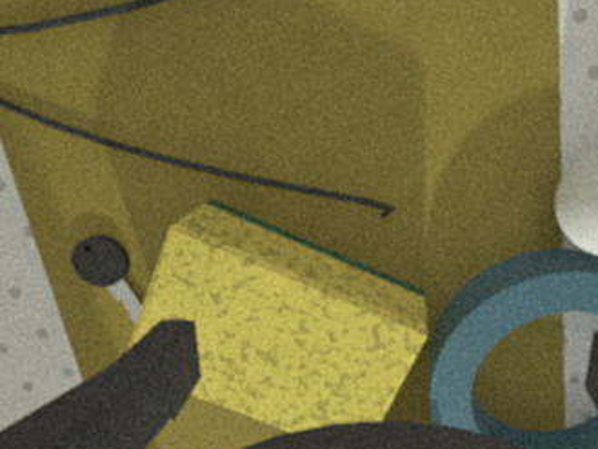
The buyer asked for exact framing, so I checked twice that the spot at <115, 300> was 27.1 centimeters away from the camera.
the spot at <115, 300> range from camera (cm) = 27.1
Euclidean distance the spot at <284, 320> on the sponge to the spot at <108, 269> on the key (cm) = 10
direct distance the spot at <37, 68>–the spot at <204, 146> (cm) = 7.7
